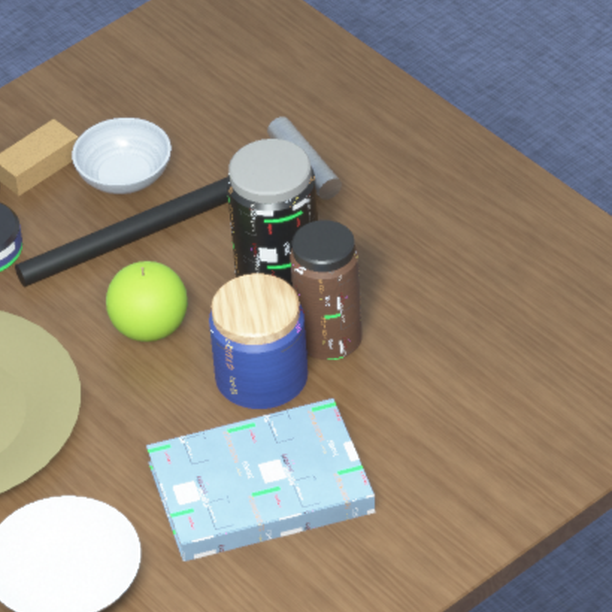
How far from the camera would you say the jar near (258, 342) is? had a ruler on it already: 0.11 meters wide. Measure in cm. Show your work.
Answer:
Real span ≈ 11.0 cm (given)
Opposite edges: (212, 345), (304, 338)
Apparent span = sqrt((304 - 212)^2 + (345 - 338)^2) = 92 px
Focal length ≈ 2870 px
Distance from the camera = focal length * real span / apparent span = 2870 * 11.0 / 92 = 343.2 cm
